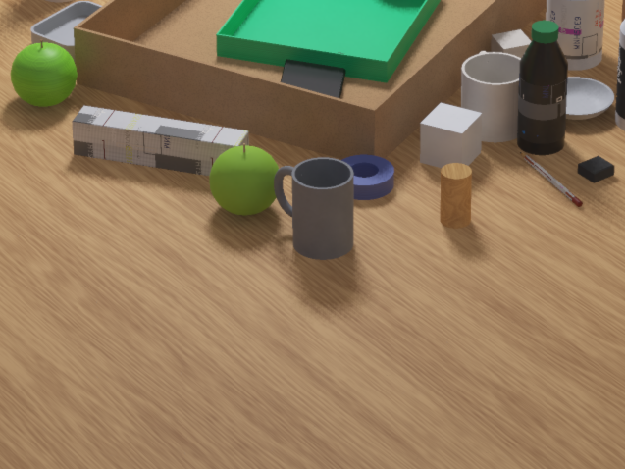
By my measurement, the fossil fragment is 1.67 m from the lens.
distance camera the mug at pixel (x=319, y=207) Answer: Approx. 3.04 m
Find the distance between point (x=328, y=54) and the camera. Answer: Approx. 3.4 m
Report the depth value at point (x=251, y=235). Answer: Approx. 3.11 m
